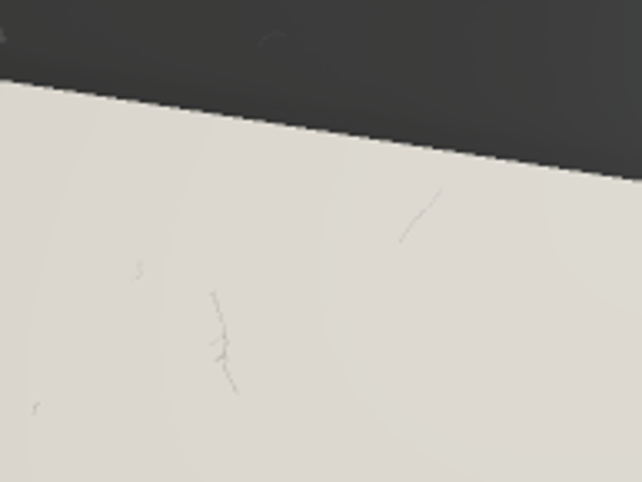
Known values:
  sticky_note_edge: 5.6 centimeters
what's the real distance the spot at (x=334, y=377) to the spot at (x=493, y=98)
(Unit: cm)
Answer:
5 centimeters
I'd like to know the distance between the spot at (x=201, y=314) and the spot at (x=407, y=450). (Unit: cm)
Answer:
4 centimeters
